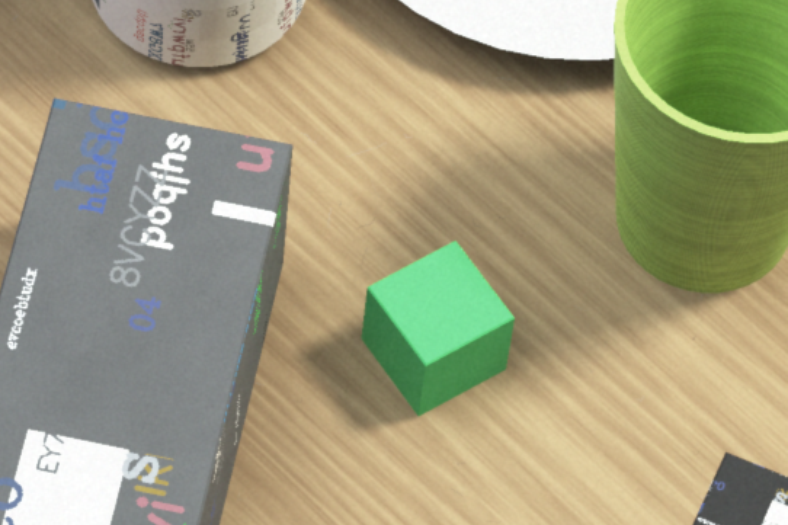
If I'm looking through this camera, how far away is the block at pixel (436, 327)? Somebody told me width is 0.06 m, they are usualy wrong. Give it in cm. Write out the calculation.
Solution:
Real span ≈ 4.3 cm
Edges: (377, 360), (496, 295)
Span in the image = √((496 − 377)² + (360 − 295)²) = 136 px
Focal length ≈ 4480 px
Depth = focal length × real span / span in the image = 4480 × 4.3 / 136 = 141.6 cm
